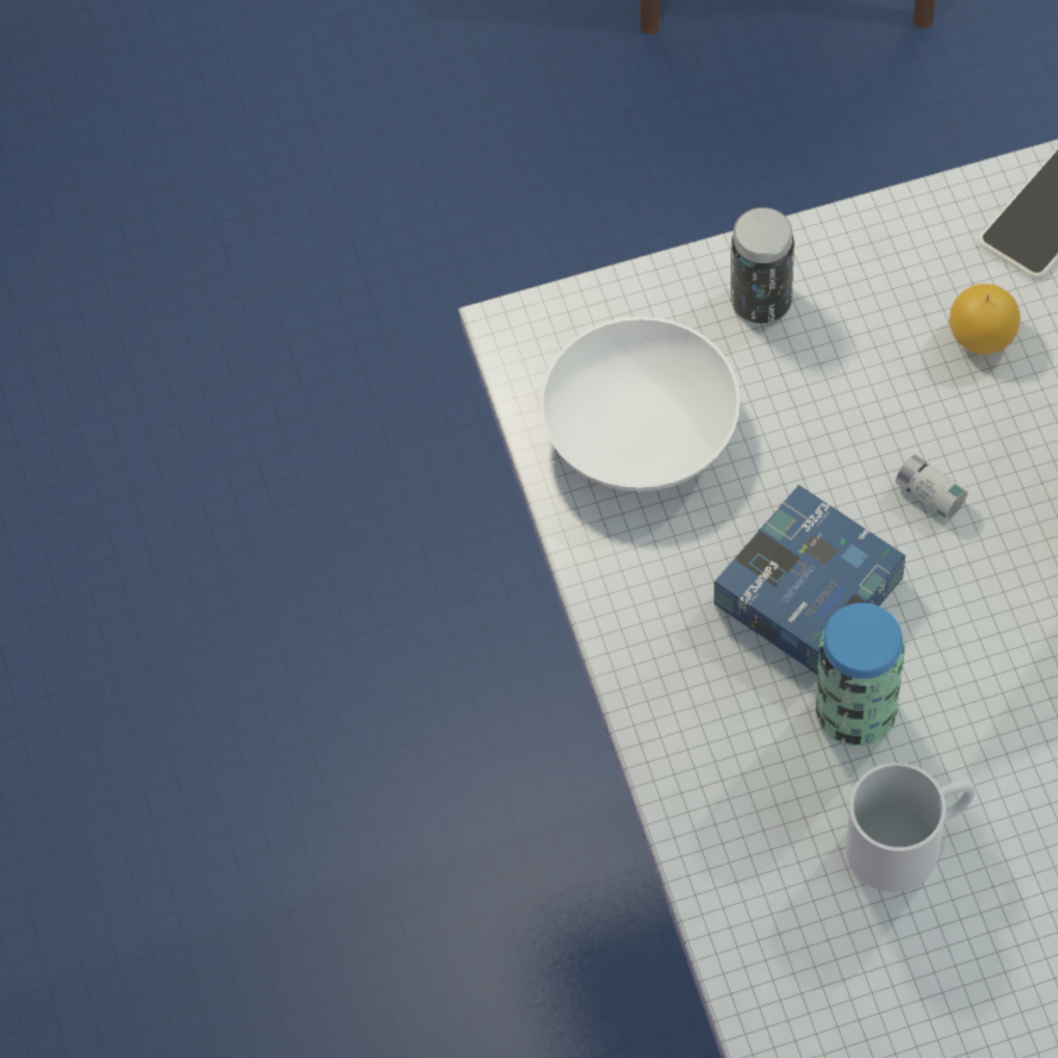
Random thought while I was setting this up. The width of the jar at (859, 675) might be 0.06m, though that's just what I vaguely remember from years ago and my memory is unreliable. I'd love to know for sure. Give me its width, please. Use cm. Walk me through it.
Distance ≈ 260.2 cm
Endpoints: (817, 670), (900, 678)
Size in pixels = √((900 - 817)² + (678 - 670)²) = 83 px
Focal length ≈ 3010 px
Real size = distance · size in pixels / focal length = 260.2 · 83 / 3010 = 7.2 cm
